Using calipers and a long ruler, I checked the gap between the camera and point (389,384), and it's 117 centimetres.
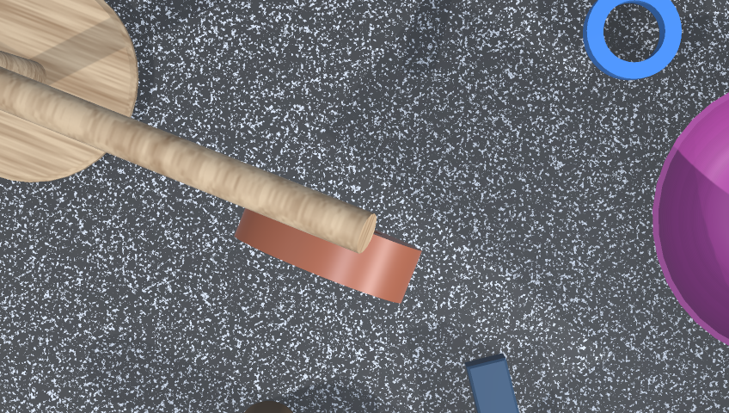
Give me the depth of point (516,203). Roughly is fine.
117 centimetres.
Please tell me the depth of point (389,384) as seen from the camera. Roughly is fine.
It's 117 centimetres.
